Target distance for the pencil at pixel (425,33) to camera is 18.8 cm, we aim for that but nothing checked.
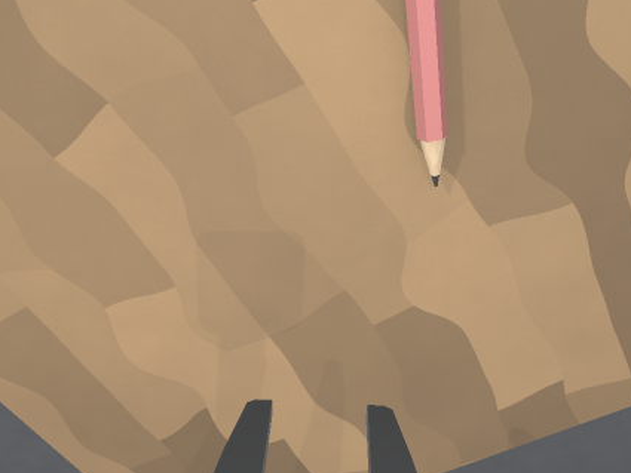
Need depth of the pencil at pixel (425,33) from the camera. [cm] 16.9 cm.
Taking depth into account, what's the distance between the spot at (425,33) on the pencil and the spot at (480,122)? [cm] 3.7 cm.
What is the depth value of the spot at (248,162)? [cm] 19.8 cm.
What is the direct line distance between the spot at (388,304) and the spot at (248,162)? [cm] 7.7 cm.
